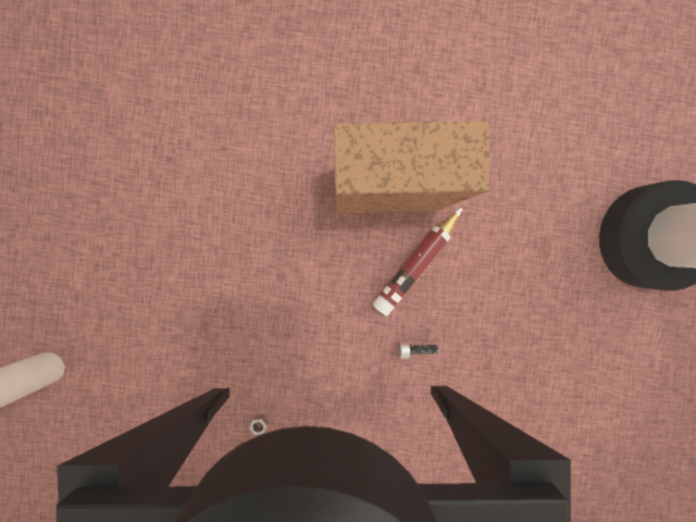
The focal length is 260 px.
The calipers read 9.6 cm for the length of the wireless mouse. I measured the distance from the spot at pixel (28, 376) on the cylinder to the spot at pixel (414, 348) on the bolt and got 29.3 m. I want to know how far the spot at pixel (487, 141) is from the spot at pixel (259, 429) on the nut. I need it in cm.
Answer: Around 27.1 cm.
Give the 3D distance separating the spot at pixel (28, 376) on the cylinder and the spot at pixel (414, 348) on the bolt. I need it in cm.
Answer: About 29.3 cm, going by the photo. Is 29.3 m a typo?
